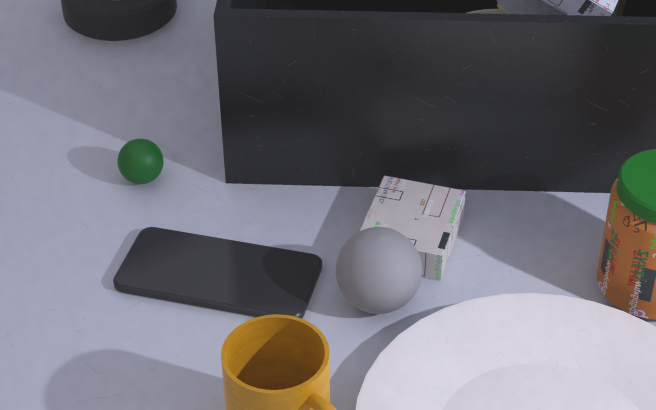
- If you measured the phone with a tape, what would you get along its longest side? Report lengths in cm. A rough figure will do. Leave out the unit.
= 16
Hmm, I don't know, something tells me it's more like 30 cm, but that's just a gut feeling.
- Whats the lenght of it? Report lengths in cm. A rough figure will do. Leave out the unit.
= 16
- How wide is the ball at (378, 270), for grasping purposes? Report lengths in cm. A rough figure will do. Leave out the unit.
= 7
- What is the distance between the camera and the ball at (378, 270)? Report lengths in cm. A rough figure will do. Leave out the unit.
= 96
